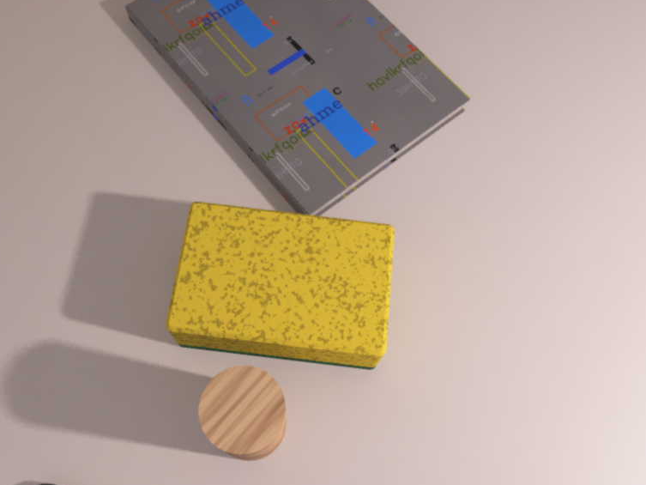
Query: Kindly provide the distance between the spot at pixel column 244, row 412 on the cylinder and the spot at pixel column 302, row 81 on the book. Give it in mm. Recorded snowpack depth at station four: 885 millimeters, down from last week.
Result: 212
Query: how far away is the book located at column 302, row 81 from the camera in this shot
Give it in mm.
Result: 380
